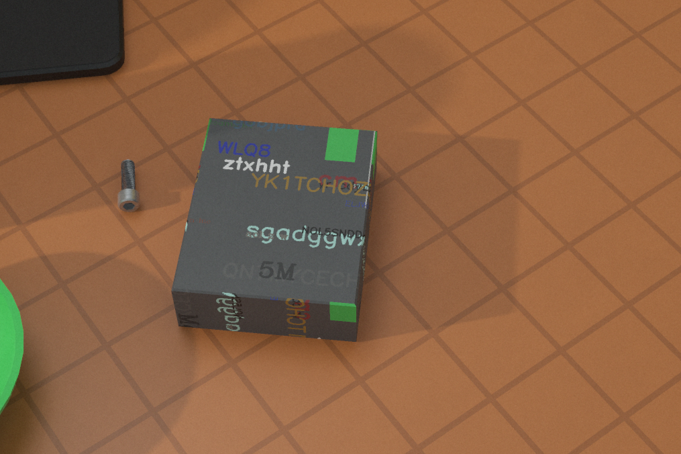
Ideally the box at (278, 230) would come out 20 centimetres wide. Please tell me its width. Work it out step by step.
Depth ≈ 51.6 cm
Edge pixels: (187, 220), (368, 236)
Apparent size = sqrt((368 - 187)^2 + (236 - 220)^2) = 182 px
Focal length ≈ 1300 px
Actual size = depth * apparent size / focal length = 51.6 * 182 / 1300 = 7.2 cm
